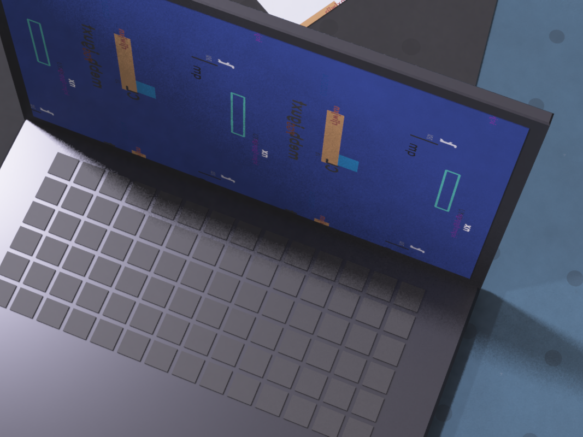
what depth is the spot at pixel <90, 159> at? 832 mm.
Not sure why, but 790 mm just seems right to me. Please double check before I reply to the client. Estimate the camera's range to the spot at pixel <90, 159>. 832 mm.
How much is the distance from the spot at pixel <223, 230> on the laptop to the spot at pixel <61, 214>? 108 mm.
